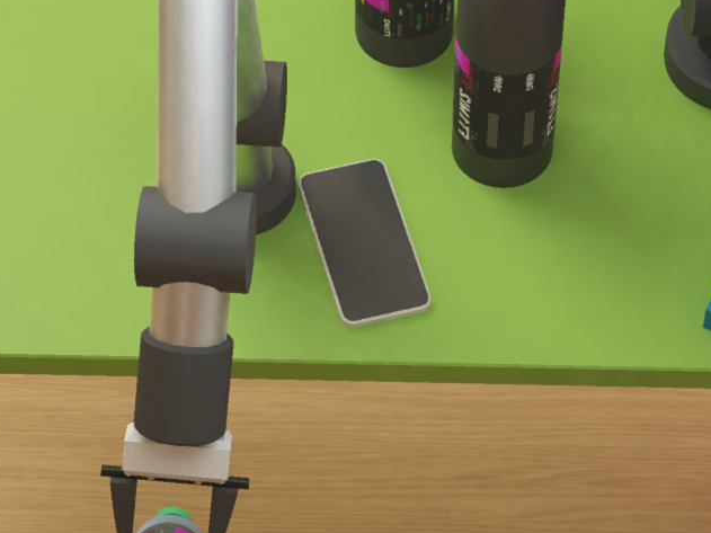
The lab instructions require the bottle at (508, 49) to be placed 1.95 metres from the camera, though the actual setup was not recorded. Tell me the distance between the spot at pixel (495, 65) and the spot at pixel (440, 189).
0.17 metres or so.
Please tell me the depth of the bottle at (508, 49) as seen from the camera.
Approximately 2.31 metres.
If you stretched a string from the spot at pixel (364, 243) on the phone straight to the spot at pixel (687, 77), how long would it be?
Roughly 0.32 metres.
